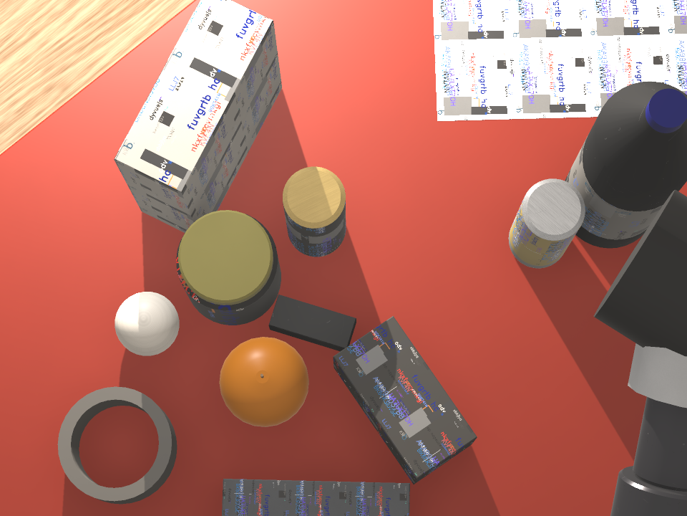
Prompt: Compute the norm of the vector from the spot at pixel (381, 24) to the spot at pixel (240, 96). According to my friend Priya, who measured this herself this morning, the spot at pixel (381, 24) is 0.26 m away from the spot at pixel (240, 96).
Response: 0.26 m.

